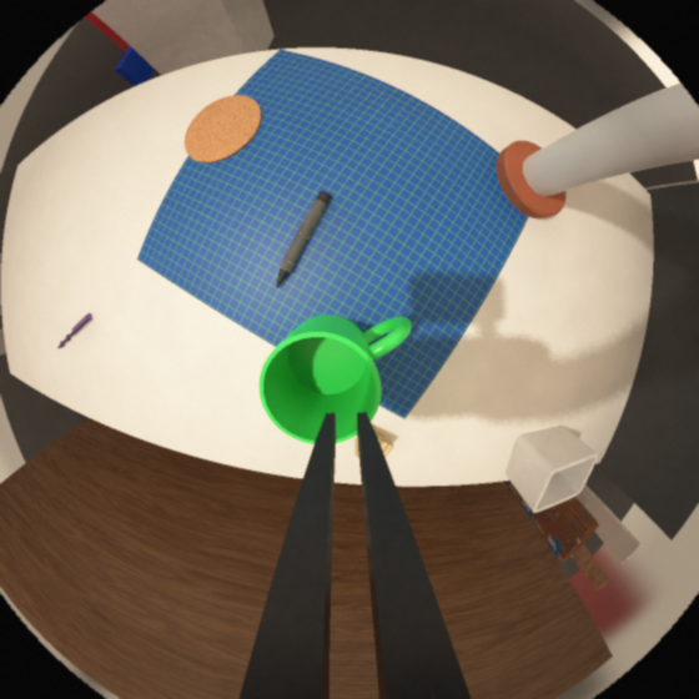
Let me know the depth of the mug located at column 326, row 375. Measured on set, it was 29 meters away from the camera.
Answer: About 0.248 meters, going by the photo. Is 29 meters a typo?
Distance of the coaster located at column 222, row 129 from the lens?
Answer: It's roughly 0.183 meters from the lens.
